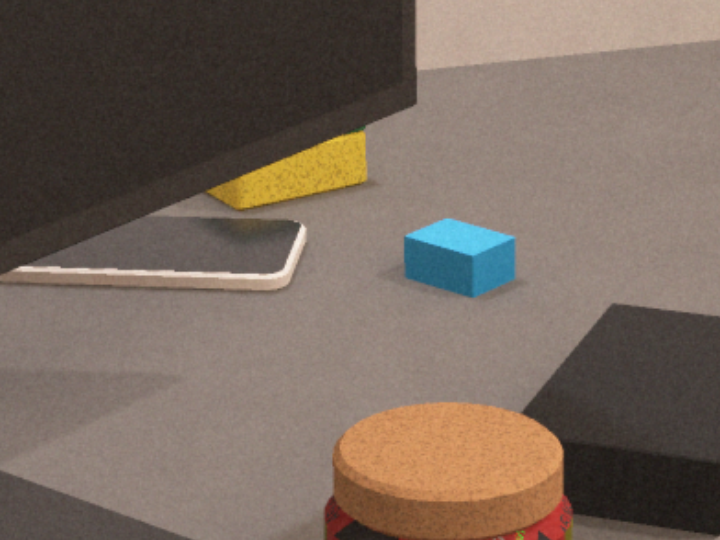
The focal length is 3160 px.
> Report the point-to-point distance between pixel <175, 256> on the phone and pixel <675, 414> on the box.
Roughly 0.298 metres.
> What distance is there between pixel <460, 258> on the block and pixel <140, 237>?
Roughly 0.149 metres.
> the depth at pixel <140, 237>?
Roughly 1.394 metres.
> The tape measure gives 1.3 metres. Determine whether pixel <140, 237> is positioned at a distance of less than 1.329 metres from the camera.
Yes.
